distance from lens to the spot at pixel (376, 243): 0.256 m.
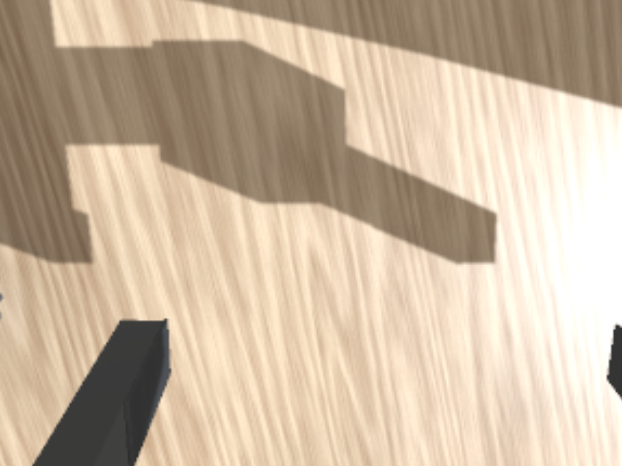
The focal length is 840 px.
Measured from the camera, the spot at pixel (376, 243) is 0.256 m away.
